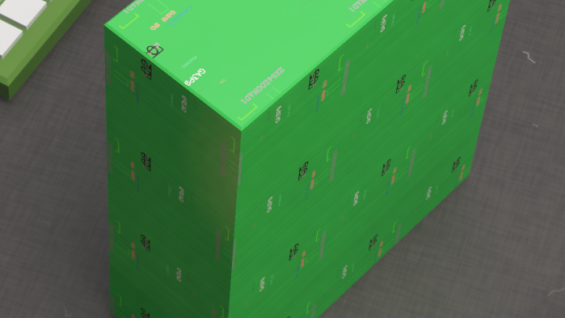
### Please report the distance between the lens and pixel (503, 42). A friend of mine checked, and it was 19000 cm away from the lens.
It looks closer to 92.7 cm, so I'd double-check that 19000 cm.

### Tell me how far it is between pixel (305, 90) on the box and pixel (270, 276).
Around 10.7 cm

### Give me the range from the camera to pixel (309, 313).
Around 82.6 cm

